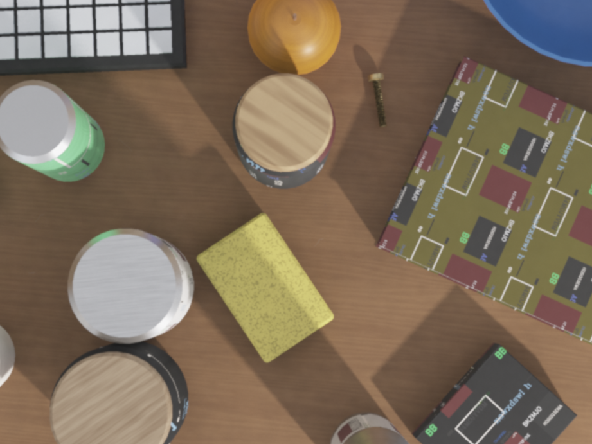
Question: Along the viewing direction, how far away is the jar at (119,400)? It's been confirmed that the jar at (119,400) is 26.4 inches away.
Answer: The camera sees the jar at (119,400) at a depth of 26.4 inches.

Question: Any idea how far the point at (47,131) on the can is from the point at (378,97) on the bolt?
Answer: The point at (47,131) on the can and the point at (378,97) on the bolt are 8.8 inches apart.

